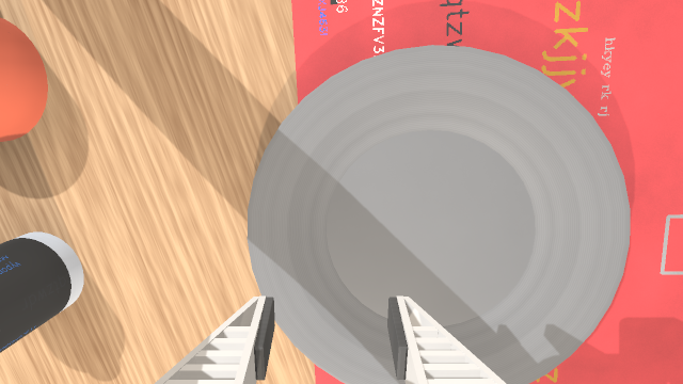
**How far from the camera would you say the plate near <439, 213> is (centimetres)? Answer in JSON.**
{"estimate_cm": 32.3}

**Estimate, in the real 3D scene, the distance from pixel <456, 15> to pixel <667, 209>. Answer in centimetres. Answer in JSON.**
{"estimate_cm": 18.8}

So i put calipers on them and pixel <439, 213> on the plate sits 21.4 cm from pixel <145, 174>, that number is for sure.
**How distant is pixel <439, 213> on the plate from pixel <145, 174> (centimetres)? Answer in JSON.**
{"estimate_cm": 21.4}

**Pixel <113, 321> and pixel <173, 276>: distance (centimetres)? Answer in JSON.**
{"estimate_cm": 6.7}

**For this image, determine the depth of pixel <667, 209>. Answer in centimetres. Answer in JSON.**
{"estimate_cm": 30.9}

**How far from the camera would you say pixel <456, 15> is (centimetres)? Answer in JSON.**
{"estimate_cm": 29.7}

